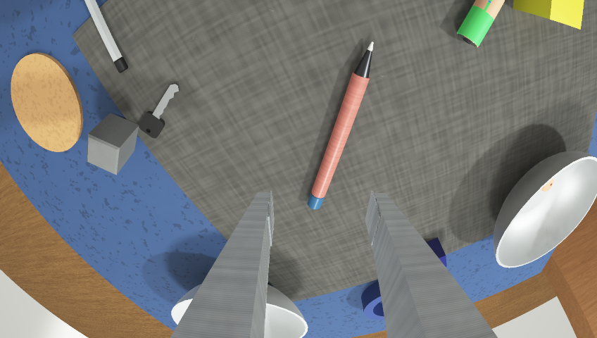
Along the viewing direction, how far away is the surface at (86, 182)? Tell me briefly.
About 237 mm.
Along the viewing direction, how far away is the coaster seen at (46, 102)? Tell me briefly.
Around 178 mm.
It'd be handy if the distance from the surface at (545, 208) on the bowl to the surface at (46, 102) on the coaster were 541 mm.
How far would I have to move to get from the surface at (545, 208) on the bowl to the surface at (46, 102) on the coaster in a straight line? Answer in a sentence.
It's about 578 mm.
